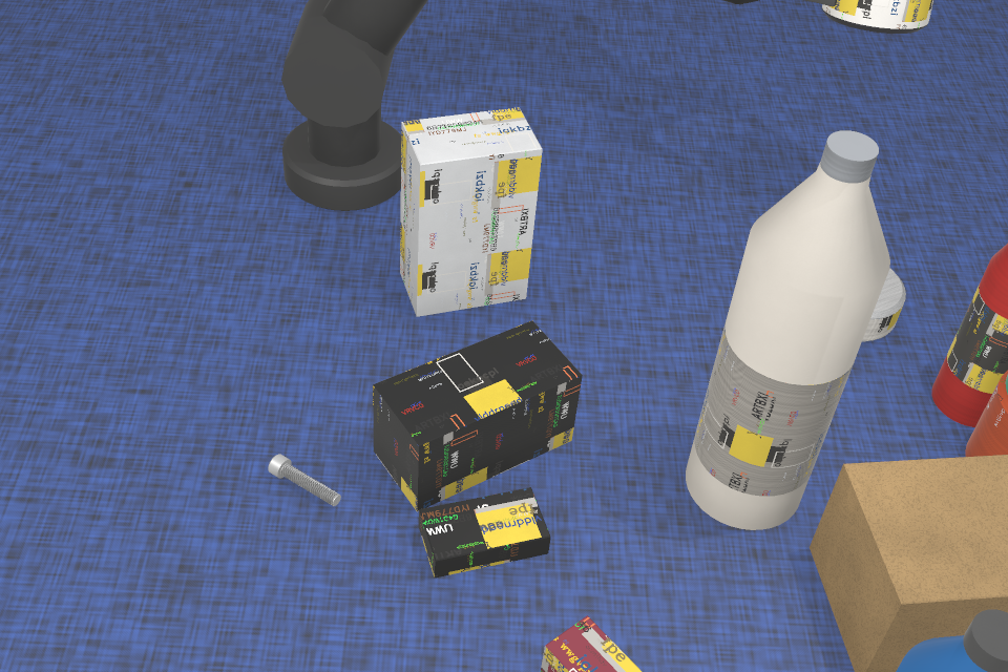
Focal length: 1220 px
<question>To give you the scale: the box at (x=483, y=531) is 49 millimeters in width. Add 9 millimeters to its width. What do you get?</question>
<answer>58 millimeters</answer>
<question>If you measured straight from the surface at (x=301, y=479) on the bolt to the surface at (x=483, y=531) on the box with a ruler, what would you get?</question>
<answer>140 millimeters</answer>
